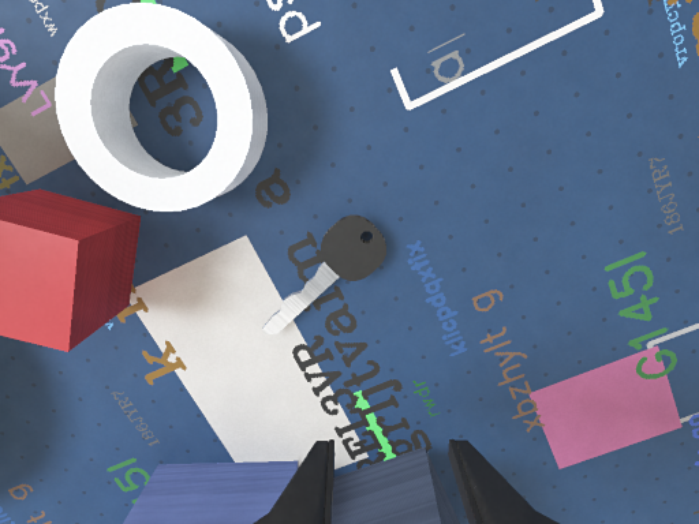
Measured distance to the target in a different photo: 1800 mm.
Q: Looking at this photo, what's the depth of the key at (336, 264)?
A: 135 mm.
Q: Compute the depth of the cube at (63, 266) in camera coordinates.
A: 107 mm.
